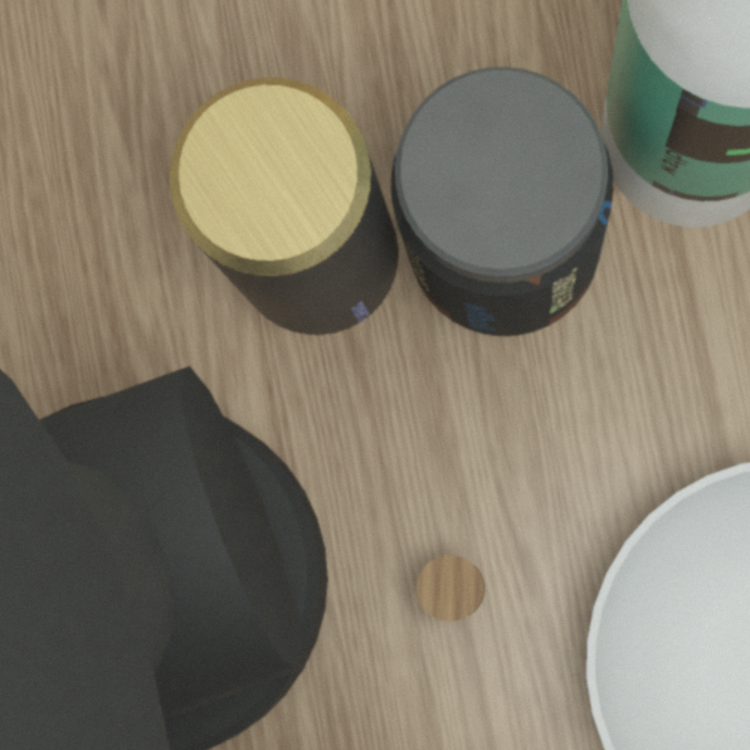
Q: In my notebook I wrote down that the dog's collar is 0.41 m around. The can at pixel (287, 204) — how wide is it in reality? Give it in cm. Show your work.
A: Distance from the camera ≈ 48.8 cm
Opposite edges: (194, 240), (376, 177)
Apparent size = sqrt((376 - 194)^2 + (240 - 177)^2) = 193 px
Focal length ≈ 1500 px
Physical size = distance from the camera * apparent size / focal length = 48.8 * 193 / 1500 = 6.3 cm
